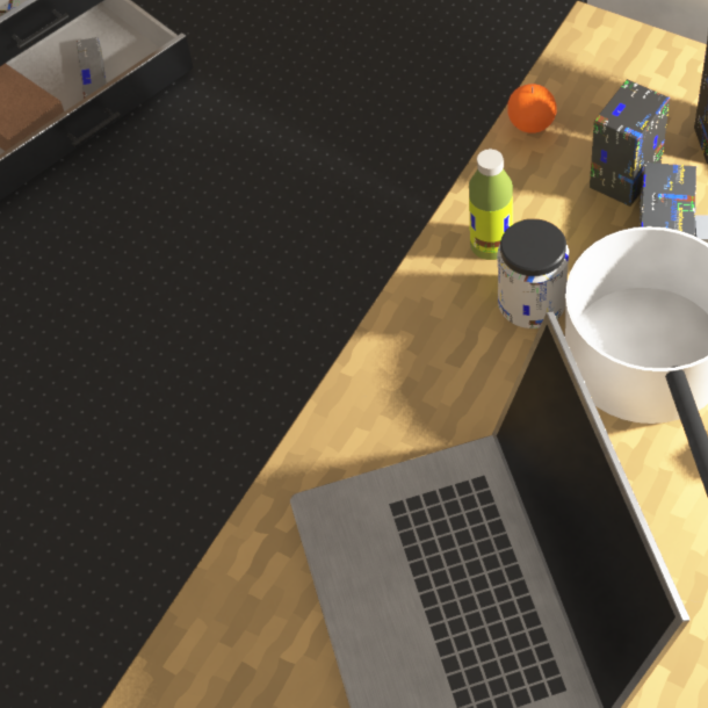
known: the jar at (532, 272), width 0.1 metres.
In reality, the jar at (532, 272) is 0.1 metres wide.
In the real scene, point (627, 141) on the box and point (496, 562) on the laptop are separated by 0.69 metres, point to point.
